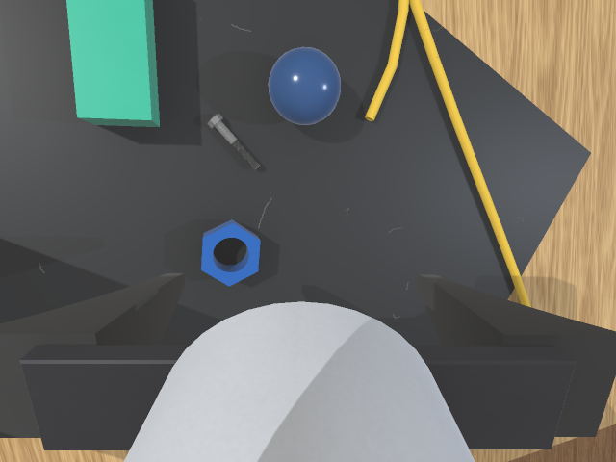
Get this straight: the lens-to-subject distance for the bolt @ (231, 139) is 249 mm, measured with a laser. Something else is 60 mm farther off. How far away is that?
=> 309 mm.
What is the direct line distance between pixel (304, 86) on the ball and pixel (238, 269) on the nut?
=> 129 mm.
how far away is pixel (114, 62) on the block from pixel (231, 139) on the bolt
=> 79 mm.
